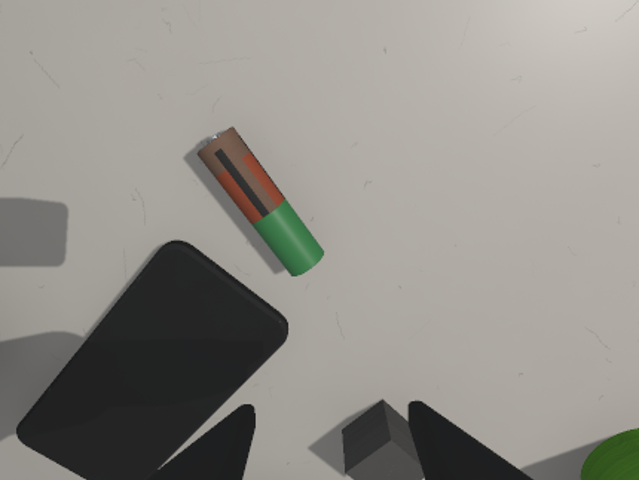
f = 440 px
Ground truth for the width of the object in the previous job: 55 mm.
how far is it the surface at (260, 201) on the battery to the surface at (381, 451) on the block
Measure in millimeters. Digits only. 131
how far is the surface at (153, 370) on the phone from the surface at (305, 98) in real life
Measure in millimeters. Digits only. 147
